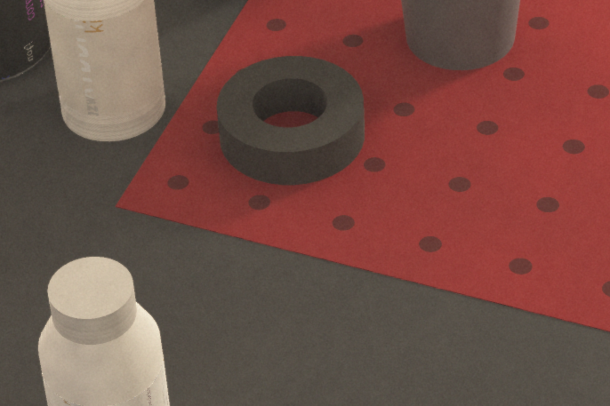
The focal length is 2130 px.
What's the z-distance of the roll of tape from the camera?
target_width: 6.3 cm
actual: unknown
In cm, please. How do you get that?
True span ~ 6.2 cm
Endpoints: (218, 120), (364, 120)
Span in pixels = 364 - 218 = 146 px
Distance = focal length * true span / span in pixels = 2130 * 6.2 / 146 = 90.5 cm
